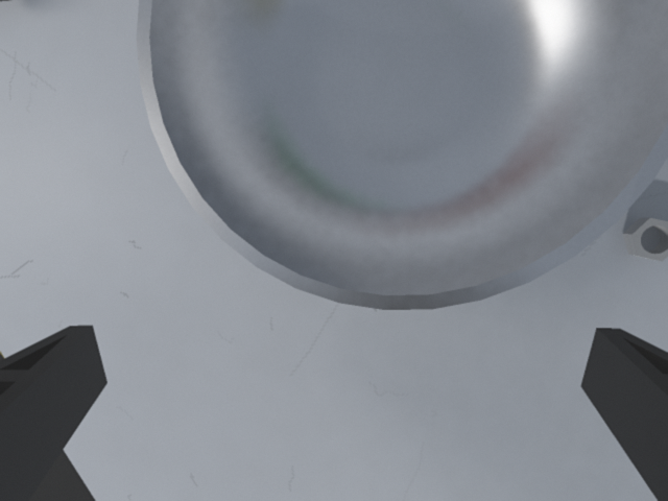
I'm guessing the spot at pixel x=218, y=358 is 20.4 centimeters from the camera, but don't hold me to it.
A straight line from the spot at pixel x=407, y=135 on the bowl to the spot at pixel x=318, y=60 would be 3.1 centimeters long.
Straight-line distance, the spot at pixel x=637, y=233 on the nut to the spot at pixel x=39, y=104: 17.2 centimeters.
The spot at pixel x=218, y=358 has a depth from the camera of 13.4 centimeters.
